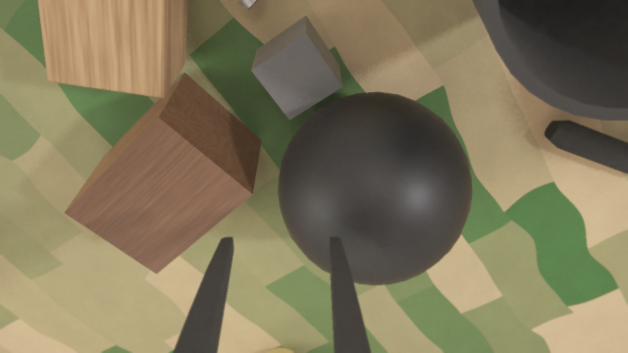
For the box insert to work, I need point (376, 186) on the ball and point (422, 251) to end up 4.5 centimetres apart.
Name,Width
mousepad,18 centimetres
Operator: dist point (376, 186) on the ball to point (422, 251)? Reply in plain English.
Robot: The distance from point (376, 186) on the ball to point (422, 251) is 2.6 centimetres.
